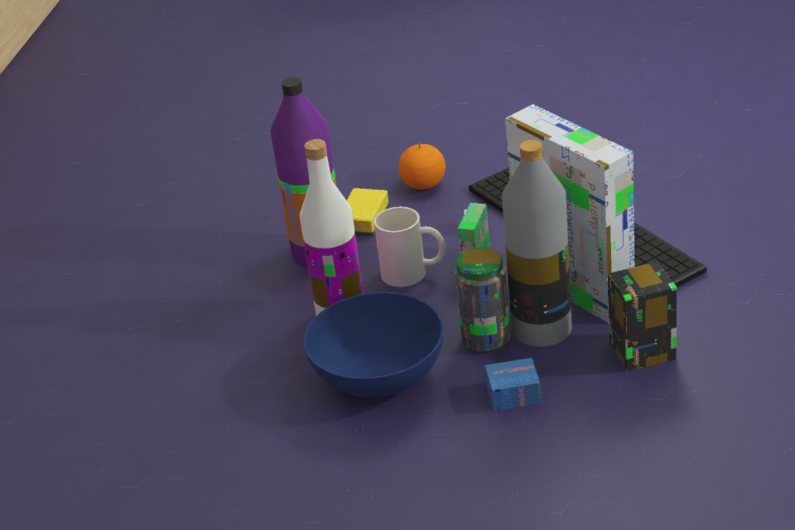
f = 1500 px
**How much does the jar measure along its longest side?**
0.15 m

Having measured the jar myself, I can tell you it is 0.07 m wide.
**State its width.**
0.07 m

